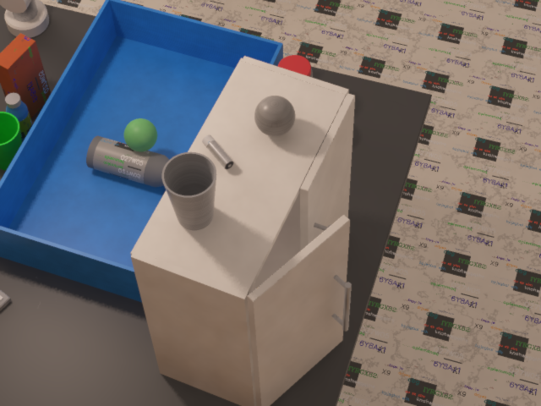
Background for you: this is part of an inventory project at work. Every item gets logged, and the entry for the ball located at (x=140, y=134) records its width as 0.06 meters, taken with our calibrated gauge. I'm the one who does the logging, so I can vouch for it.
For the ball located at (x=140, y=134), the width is 0.06 meters.
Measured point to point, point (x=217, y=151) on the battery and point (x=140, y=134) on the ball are 0.44 meters apart.
